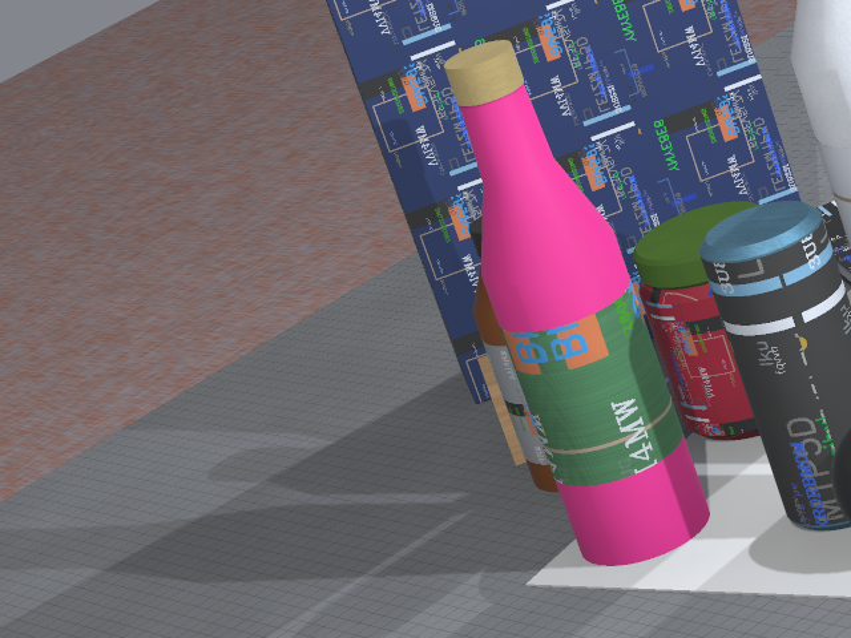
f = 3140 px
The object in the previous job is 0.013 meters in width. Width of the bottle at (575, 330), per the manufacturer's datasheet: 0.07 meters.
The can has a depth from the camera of 1.55 meters.
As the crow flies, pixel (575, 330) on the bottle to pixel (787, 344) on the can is 0.11 meters.
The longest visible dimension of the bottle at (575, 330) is 0.28 meters.
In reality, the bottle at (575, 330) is 0.07 meters wide.
